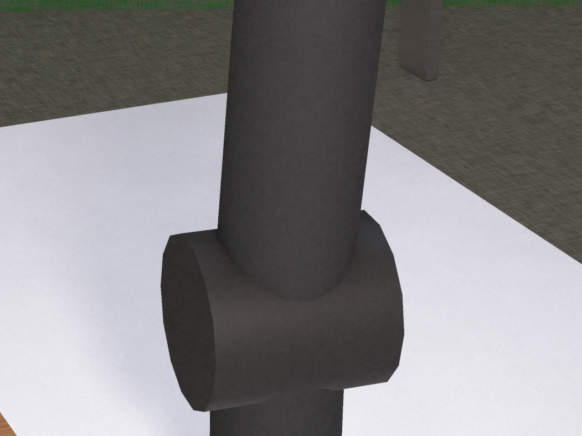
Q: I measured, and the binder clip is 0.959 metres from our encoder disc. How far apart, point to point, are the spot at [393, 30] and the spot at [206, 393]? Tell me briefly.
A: I'd say 3.736 metres.
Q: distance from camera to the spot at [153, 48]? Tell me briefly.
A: Maybe 4.159 metres.
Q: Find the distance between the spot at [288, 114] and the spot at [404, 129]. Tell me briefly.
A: Roughly 3.152 metres in a straight line.
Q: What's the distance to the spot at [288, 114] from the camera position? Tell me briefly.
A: Approximately 0.589 metres.
